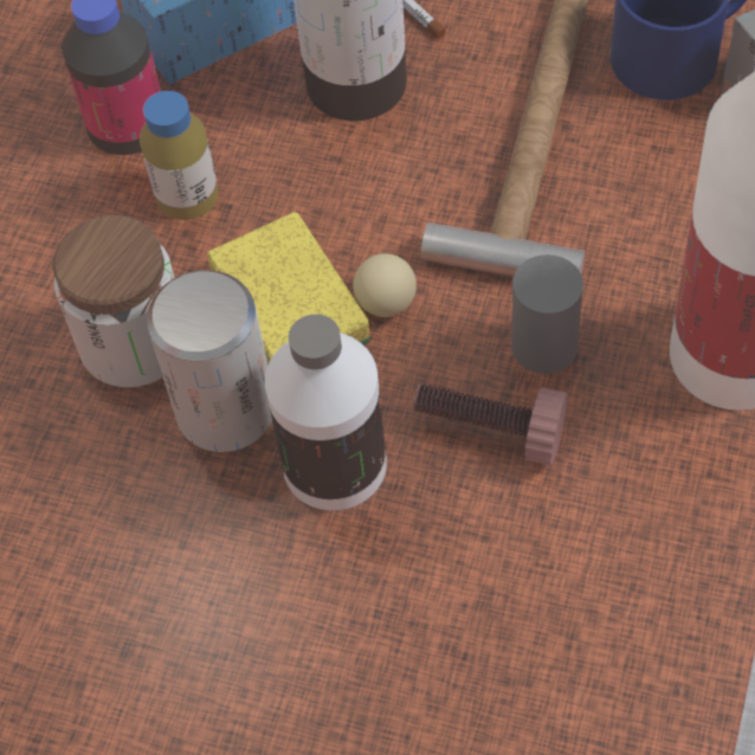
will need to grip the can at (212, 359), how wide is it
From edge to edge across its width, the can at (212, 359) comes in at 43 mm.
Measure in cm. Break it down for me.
Physical span = 4.3 cm, as given
Answer: 4.3 cm
